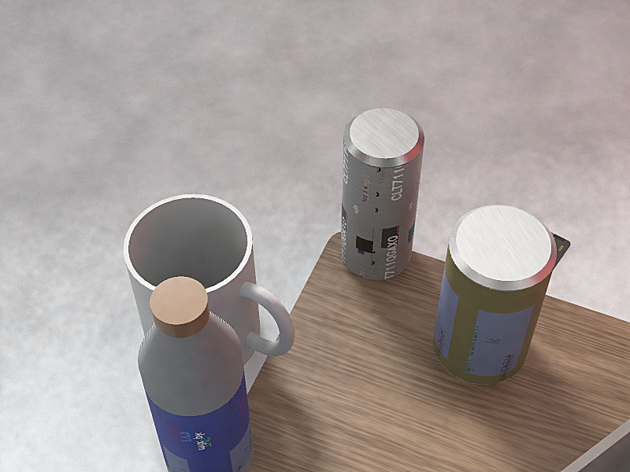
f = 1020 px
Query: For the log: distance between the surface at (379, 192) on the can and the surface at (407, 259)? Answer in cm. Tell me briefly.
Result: Approximately 9.5 centimetres.
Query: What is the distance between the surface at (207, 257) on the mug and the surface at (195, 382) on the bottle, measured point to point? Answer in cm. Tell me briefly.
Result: About 18.3 centimetres apart.
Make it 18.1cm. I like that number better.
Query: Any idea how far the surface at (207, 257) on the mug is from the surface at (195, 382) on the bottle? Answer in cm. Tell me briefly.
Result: 18.3 centimetres or so.
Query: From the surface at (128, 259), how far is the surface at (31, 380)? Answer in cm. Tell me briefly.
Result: 13.6 centimetres
